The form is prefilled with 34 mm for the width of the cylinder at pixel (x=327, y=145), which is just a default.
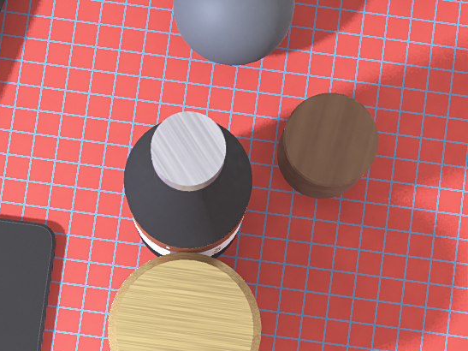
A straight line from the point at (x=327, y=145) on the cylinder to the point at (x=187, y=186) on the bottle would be 196 mm long.
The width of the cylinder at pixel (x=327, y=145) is 49 mm.
